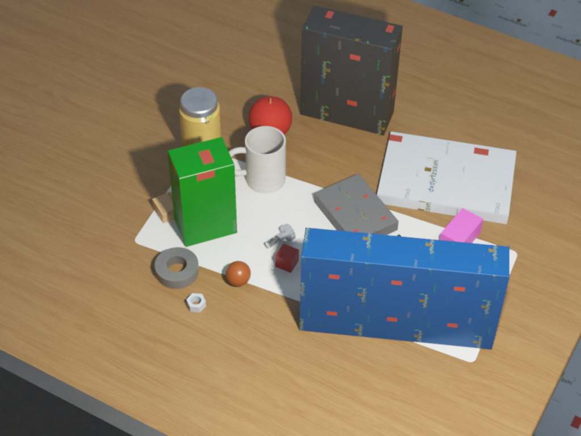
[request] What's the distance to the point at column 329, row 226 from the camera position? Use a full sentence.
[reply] Seen from the camera, the point at column 329, row 226 lies at a depth of 194 cm.
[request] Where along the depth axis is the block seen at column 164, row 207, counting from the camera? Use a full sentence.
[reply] The camera is separated from the block seen at column 164, row 207 by 194 cm.
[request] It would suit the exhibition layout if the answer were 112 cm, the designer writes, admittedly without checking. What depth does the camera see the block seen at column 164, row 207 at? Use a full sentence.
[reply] The range from the camera to the block seen at column 164, row 207 is 194 cm.
